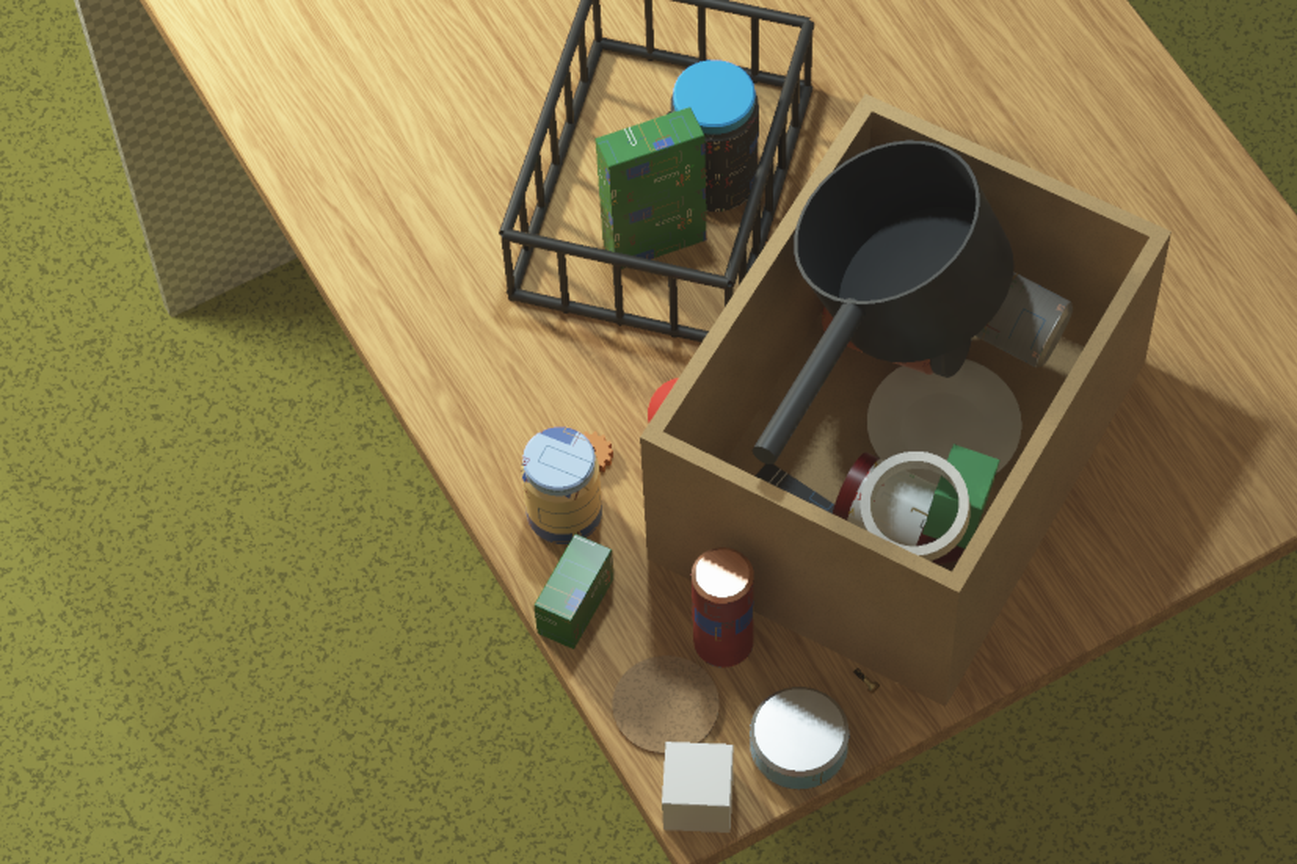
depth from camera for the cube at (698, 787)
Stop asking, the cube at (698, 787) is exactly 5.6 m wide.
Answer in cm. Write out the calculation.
5.6 m can't be right, so I'll go by the picture.
True span ≈ 5.7 cm
Endpoints: (664, 785), (731, 788)
Apparent span = sqrt((731 - 664)^2 + (788 - 785)^2) = 67 px
Focal length ≈ 3330 px
Depth = focal length * true span / apparent span = 3330 * 5.7 / 67 = 283.3 cm
